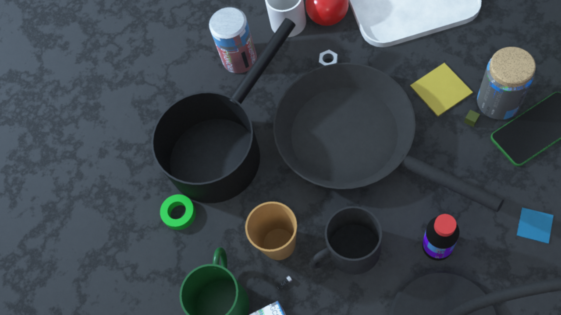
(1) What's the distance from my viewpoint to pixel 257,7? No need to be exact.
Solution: Approx. 49 in
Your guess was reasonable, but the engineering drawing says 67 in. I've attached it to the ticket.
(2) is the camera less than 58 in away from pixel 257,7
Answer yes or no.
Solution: No
